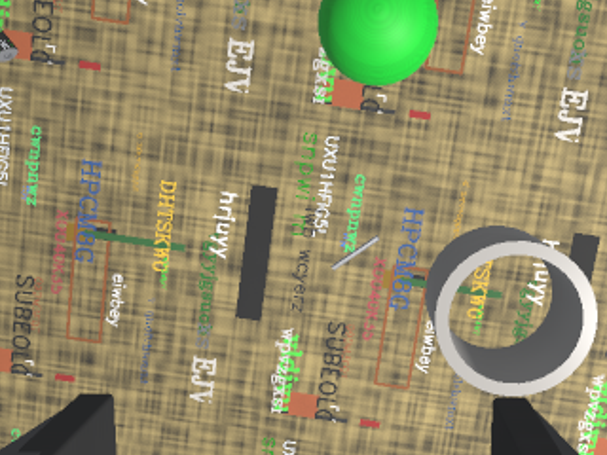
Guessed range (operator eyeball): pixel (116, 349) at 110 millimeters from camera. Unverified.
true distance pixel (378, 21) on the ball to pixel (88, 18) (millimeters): 194
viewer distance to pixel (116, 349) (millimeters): 360
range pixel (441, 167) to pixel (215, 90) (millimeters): 153
